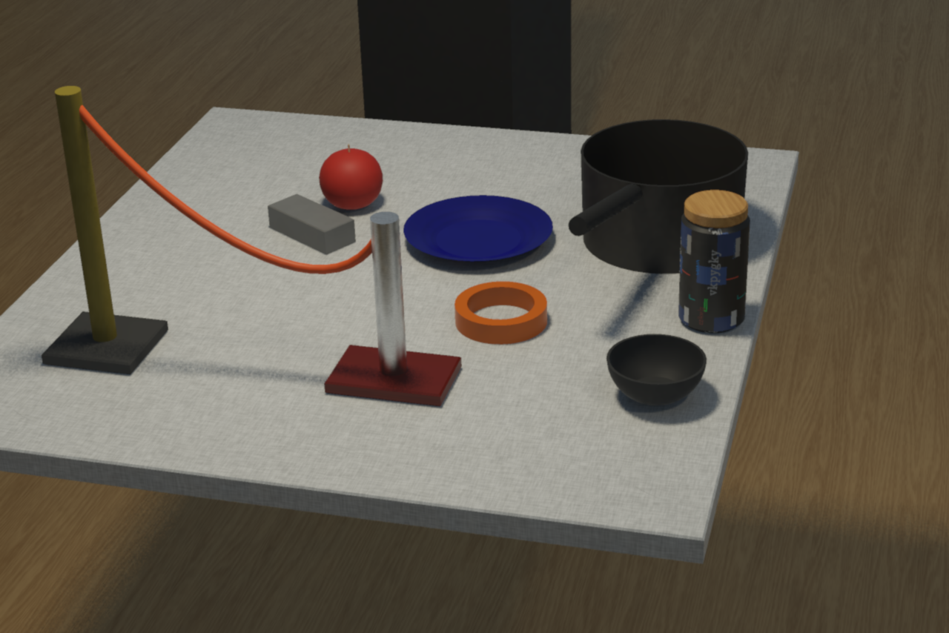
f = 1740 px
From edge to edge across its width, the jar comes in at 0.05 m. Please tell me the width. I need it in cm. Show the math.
Actual size ≈ 5.0 cm (as stated)
There's nothing to calculate: the width is 5.0 cm.
